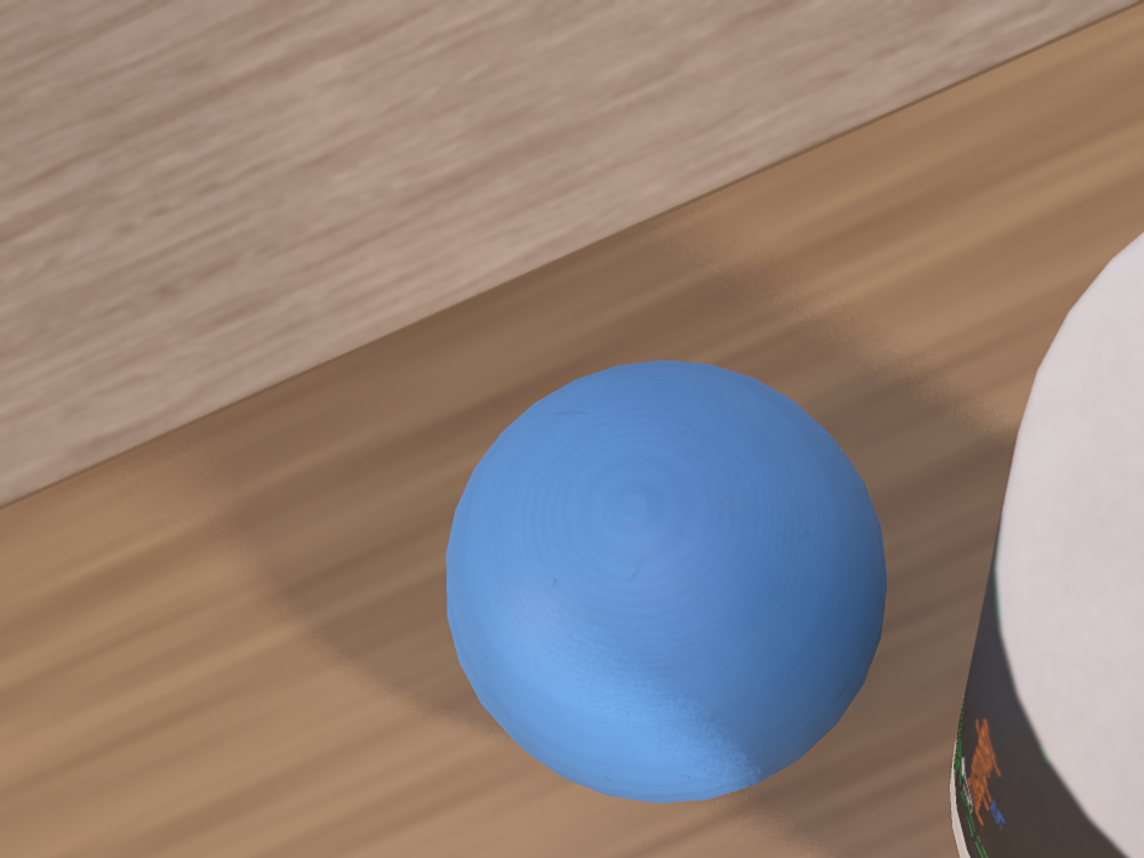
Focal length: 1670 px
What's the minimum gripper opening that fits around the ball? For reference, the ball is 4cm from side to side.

4cm

